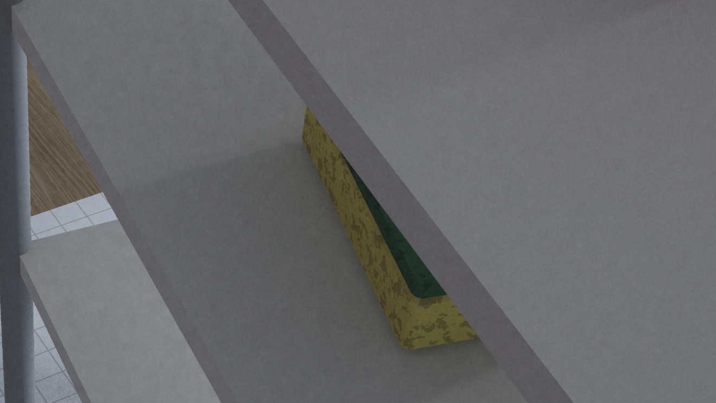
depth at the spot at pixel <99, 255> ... 64.8 cm.
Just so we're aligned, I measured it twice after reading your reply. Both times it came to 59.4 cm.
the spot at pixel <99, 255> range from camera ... 59.4 cm.
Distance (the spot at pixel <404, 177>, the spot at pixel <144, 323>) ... 31.5 cm.
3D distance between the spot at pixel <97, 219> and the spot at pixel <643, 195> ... 74.1 cm.
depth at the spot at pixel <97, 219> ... 98.1 cm.
